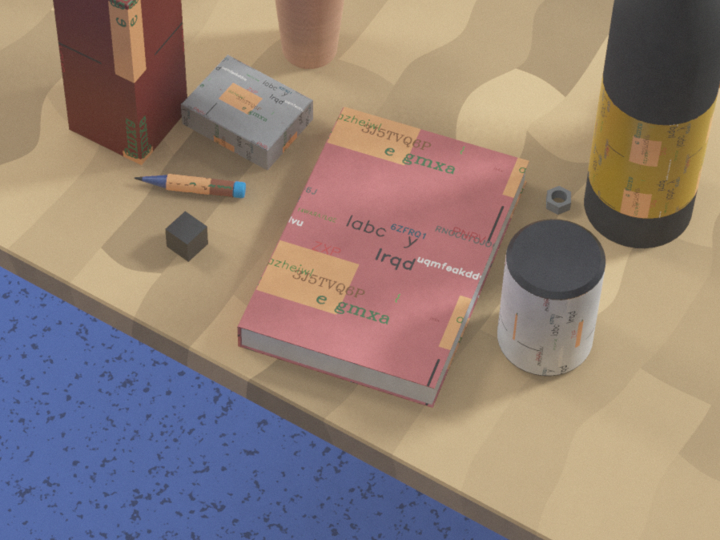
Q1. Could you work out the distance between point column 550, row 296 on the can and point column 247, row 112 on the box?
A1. 1.1 ft

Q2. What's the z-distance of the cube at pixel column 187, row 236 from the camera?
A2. 6.3 ft

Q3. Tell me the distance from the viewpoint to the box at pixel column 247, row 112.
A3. 6.5 ft

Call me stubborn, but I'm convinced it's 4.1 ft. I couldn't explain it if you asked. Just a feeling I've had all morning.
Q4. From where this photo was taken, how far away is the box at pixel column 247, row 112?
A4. 6.5 ft

